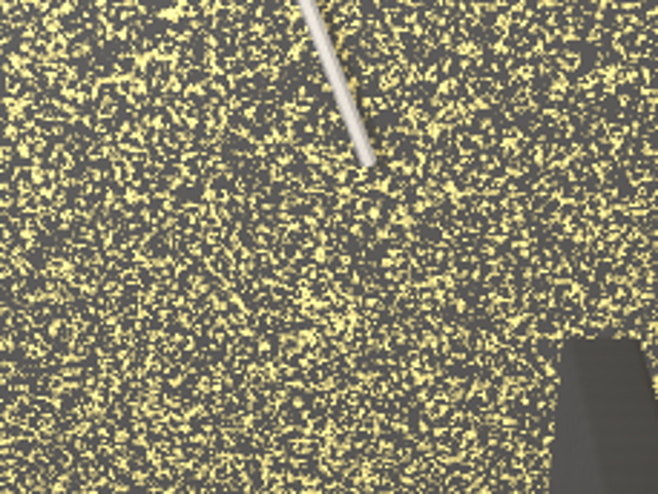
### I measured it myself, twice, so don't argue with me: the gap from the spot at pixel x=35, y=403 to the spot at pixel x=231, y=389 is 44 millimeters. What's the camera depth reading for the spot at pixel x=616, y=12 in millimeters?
274

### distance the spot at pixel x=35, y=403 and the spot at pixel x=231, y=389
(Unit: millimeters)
44

